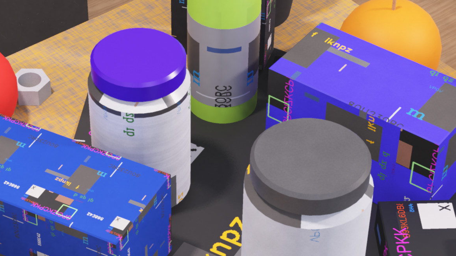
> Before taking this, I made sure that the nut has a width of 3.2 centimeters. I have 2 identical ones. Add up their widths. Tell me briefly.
Going by the figure you gave, it's 6.4 centimeters.
